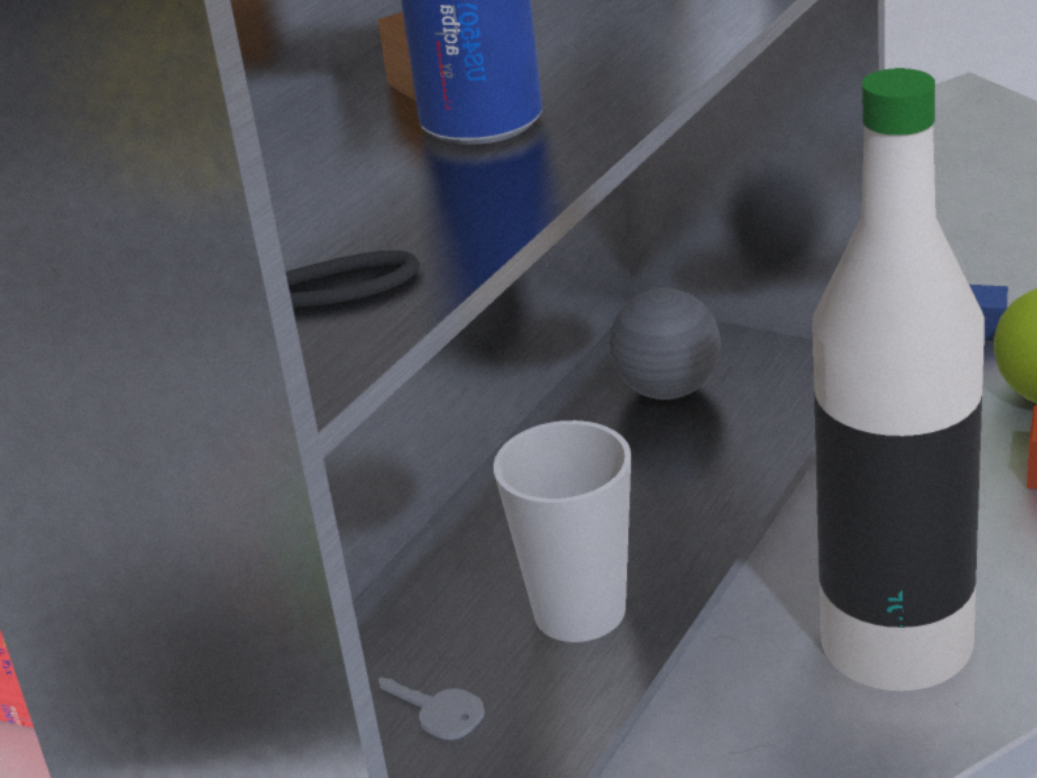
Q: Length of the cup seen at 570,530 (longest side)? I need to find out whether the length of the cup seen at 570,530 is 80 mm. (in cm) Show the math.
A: Depth ~ 84.9 cm
Opposite edges: (562, 422), (562, 640)
Size in the image = 640 - 422 = 218 px
Focal length ~ 1700 px
True size = depth * size in the image / focal length = 84.9 * 218 / 1700 = 10.9 cm
